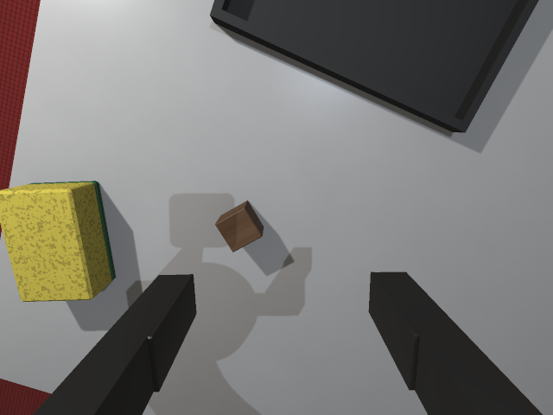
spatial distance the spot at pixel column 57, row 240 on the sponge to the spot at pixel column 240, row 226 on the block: 13.8cm
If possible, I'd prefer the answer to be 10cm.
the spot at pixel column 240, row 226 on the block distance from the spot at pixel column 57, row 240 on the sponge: 13.8cm
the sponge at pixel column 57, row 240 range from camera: 23.5cm
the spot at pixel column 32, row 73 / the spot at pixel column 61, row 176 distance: 8.2cm
